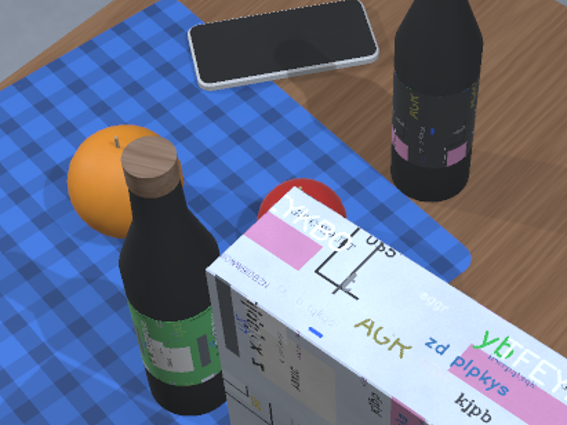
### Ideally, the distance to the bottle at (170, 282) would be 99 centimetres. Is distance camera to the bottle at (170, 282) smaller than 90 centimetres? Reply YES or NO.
YES

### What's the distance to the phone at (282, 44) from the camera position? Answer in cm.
105.5 centimetres

